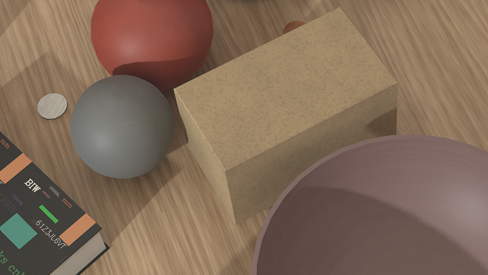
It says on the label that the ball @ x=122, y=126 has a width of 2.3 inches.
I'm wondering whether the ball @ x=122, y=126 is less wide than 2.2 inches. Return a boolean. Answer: False
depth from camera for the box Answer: 25.3 inches.
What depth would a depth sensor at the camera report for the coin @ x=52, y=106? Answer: 28.7 inches.
